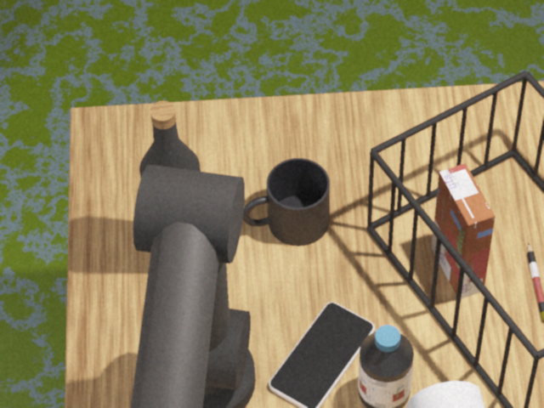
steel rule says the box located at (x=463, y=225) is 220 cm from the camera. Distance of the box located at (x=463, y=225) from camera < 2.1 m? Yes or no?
no
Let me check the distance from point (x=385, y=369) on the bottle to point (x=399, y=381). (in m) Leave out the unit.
0.03
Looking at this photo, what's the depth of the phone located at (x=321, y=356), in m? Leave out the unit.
2.27
